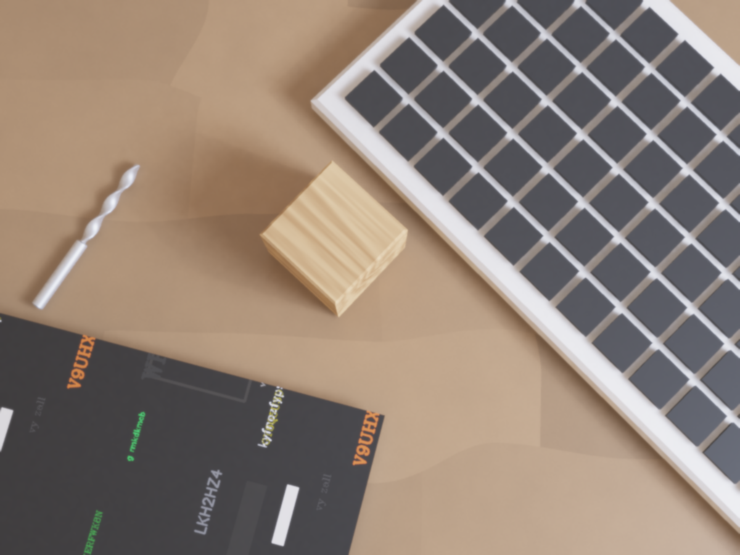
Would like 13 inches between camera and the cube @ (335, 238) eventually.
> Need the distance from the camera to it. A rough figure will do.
16 inches.
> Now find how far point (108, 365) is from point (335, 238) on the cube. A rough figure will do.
4 inches.
